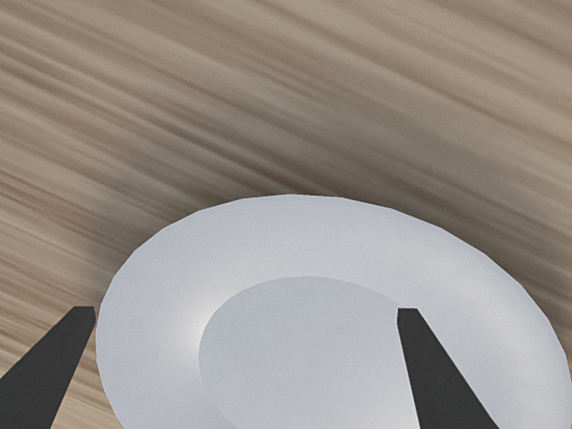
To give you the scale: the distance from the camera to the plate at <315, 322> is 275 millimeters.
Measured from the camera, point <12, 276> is 308 millimeters away.
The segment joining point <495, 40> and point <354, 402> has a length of 193 millimeters.
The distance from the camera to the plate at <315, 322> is 275 millimeters.
